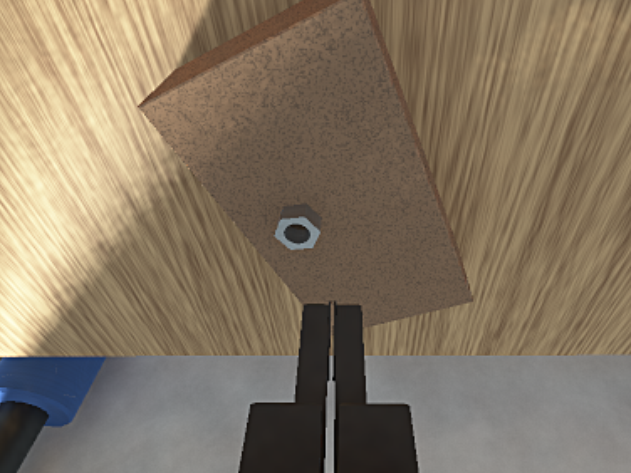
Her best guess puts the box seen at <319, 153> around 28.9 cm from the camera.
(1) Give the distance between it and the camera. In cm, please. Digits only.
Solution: 16.4
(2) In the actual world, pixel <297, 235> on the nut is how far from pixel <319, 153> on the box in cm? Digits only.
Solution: 4.5
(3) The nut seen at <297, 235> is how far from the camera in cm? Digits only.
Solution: 19
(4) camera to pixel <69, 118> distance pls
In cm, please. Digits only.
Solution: 21.3
